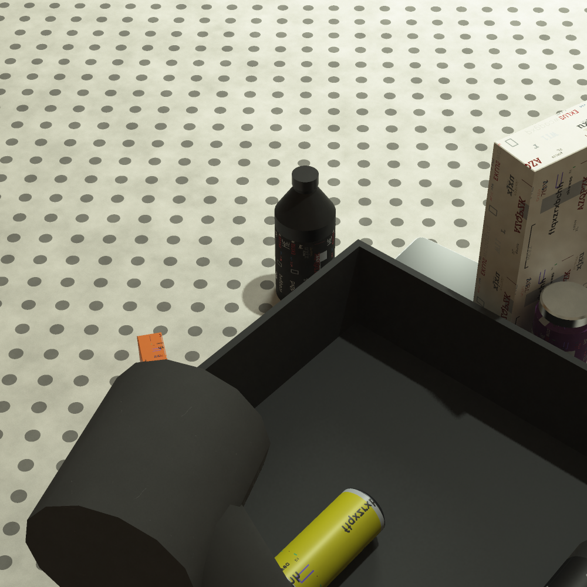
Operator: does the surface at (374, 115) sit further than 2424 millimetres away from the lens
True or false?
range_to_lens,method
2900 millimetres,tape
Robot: true
